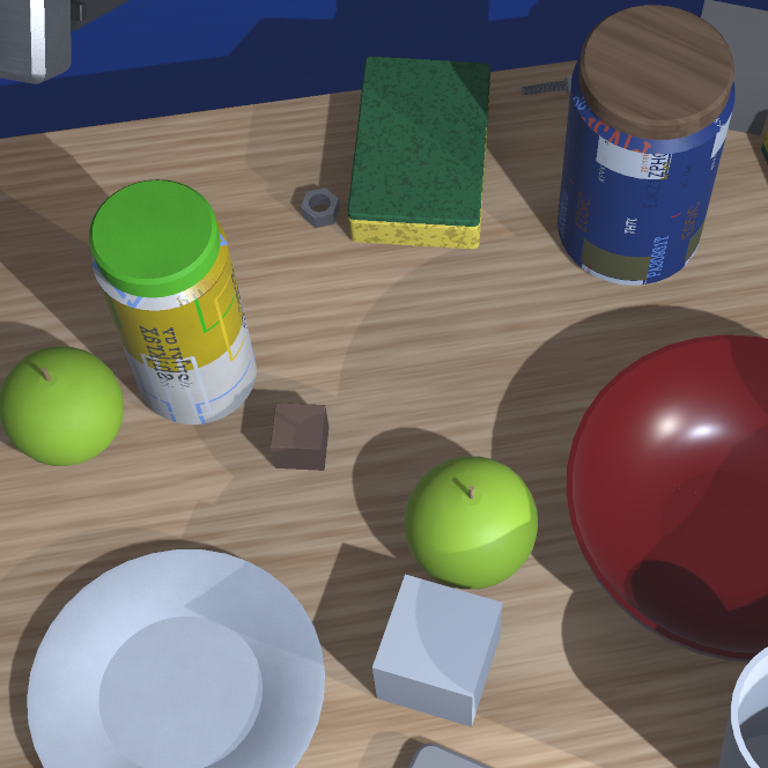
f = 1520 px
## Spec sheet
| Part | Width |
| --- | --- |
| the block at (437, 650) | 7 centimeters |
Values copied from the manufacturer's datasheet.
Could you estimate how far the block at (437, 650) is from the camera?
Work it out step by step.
Actual size = 7.0 cm (from the question)
Opposite edges: (384, 634), (491, 666)
Size in pixels = sqrt((491 - 384)^2 + (666 - 634)^2) = 112 px
Depth = focal length * actual size / size in pixels = 1520 * 7.0 / 112 = 95.0 cm
